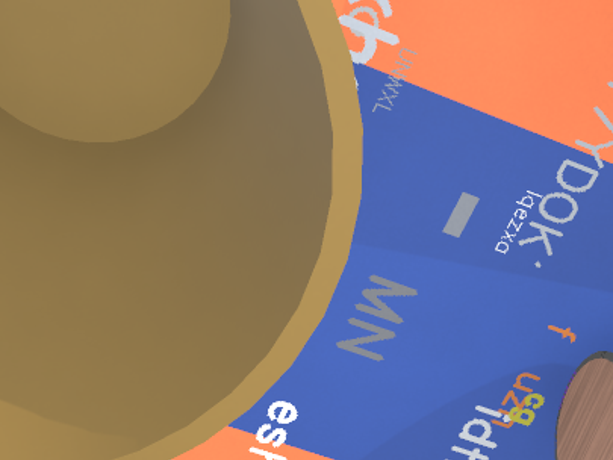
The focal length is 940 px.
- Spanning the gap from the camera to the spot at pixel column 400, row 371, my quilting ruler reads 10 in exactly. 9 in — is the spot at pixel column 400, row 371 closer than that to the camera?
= nope
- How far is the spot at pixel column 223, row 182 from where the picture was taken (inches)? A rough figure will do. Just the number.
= 7
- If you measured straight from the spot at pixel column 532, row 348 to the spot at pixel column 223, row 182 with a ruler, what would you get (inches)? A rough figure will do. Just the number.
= 5
